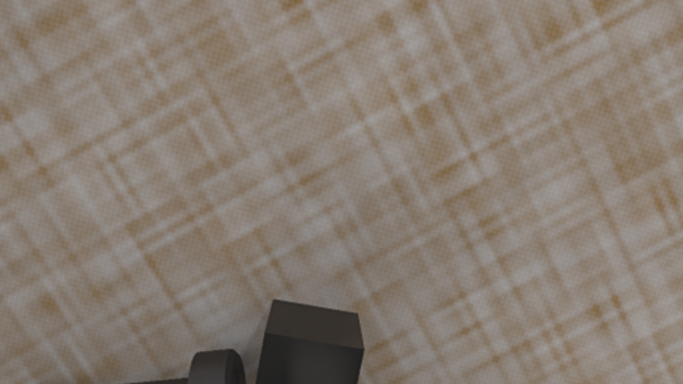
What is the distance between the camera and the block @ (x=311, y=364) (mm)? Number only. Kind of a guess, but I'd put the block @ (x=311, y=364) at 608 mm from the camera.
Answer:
157
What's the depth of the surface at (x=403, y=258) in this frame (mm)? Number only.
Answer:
184
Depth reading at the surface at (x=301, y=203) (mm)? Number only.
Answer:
180
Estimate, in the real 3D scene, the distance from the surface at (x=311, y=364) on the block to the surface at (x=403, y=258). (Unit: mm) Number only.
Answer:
47
